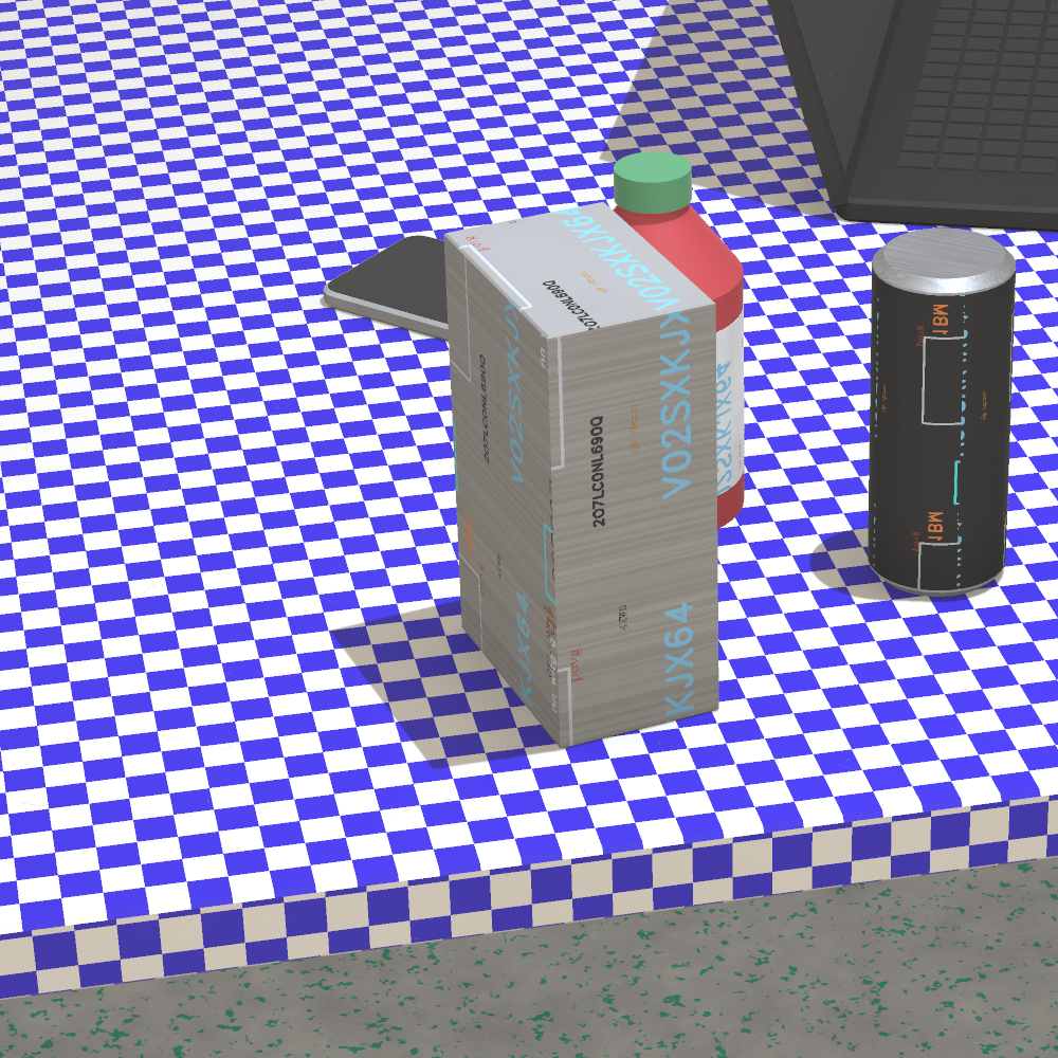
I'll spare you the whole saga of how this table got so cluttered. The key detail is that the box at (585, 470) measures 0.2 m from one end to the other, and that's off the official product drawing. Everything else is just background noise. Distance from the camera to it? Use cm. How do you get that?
True size = 20.0 cm, as given
Edge pixels: (576, 207), (601, 738)
Size in the image = sqrt((601 - 576)^2 + (738 - 207)^2) = 532 px
Focal length: about 3710 px
Depth = focal length * true size / size in the image = 3710 * 20.0 / 532 = 139.5 cm
